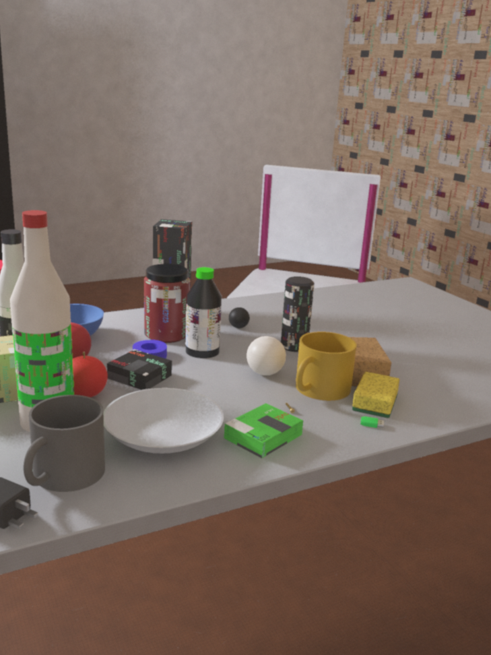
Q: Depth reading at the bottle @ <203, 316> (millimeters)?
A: 1140 mm.
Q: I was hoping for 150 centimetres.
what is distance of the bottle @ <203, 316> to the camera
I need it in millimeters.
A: 1140 mm.
